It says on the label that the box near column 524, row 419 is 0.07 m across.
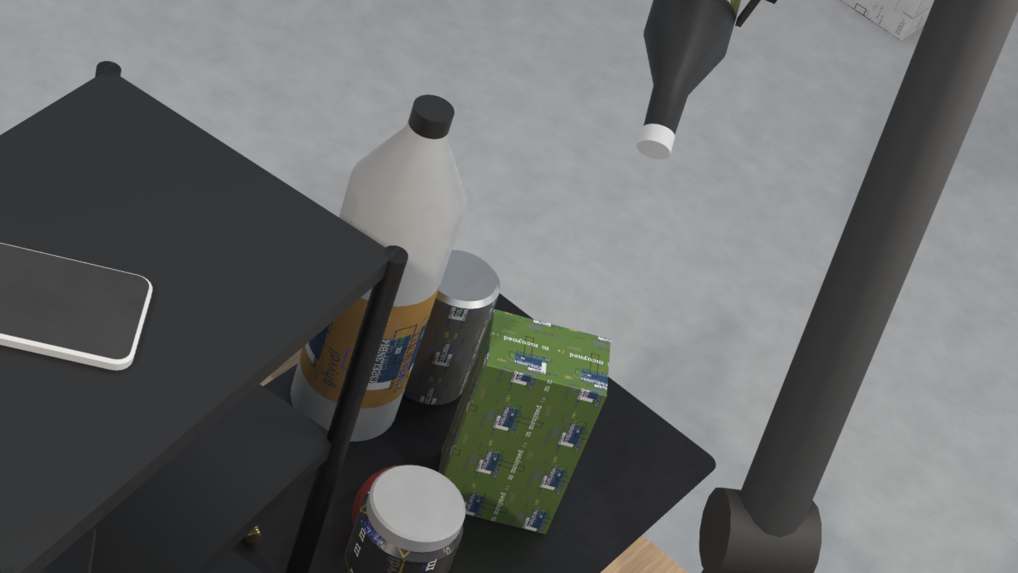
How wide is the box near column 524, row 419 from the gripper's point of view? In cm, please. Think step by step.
Physical span = 7.0 cm, as given
Answer: 7.0 cm
